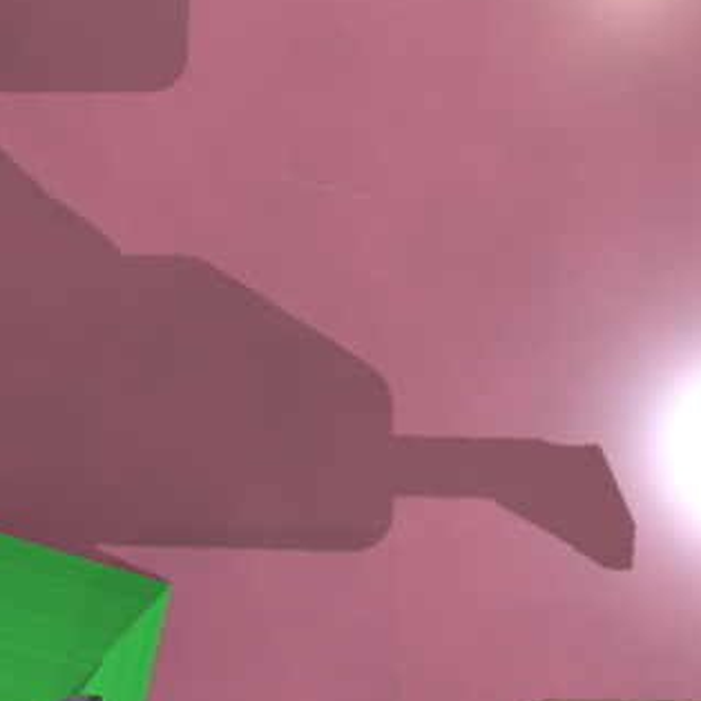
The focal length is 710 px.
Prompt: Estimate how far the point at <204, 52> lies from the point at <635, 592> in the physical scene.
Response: around 136 mm

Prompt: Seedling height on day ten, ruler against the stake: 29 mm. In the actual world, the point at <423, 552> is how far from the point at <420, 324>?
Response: around 49 mm

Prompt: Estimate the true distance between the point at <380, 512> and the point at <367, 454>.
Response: around 13 mm

